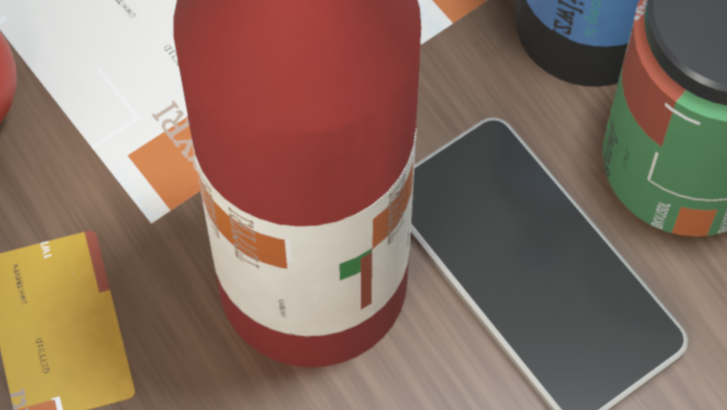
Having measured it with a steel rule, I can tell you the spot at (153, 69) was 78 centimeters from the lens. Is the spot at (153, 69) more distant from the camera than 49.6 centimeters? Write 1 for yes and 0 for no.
1
